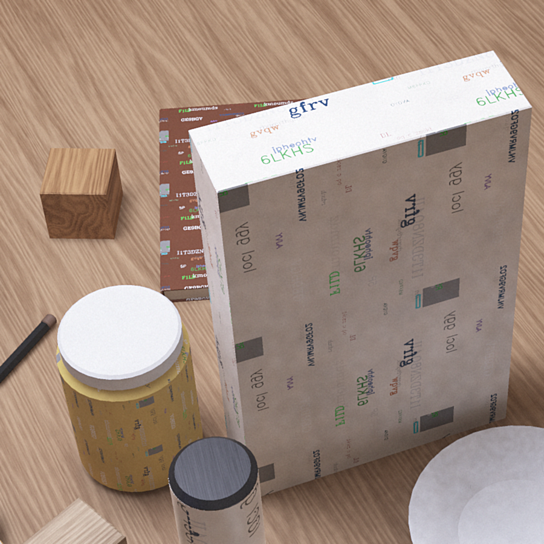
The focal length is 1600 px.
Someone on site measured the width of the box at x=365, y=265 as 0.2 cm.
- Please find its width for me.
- I think there's been a mix-up: it looks like 0.199 metres, not 0.2 cm.
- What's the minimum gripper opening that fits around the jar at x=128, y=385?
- 0.084 metres
